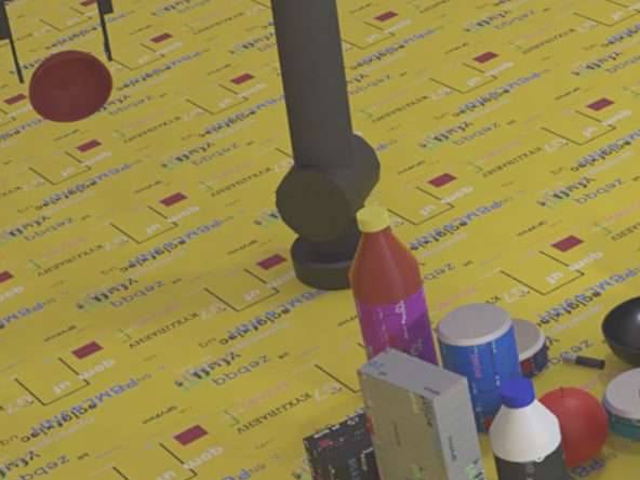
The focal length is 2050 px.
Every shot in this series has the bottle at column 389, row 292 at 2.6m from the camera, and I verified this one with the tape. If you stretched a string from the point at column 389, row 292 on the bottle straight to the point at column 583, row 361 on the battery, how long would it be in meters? 0.29
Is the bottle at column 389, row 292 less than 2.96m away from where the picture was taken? Yes.
